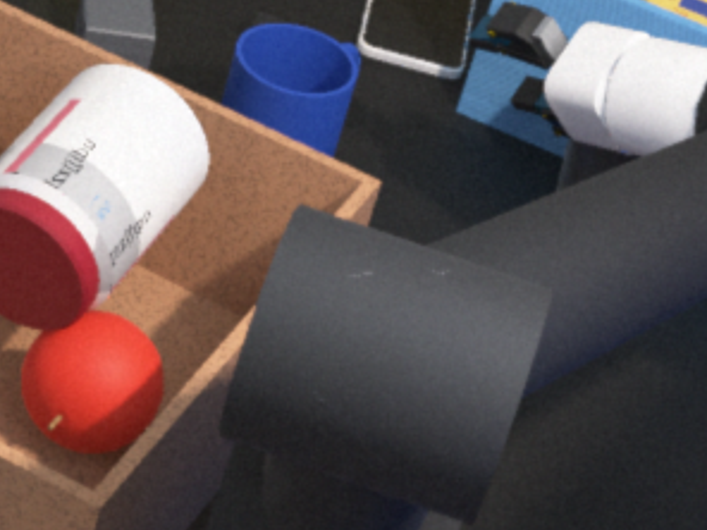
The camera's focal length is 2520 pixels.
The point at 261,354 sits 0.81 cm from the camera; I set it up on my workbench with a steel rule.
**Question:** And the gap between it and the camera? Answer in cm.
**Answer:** That 0.81 cm doesn't fit this picture. I'd estimate 84.9 cm.

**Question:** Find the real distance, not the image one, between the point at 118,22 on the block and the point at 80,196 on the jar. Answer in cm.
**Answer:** 33.4 cm

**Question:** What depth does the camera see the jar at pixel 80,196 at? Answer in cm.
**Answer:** 119.2 cm

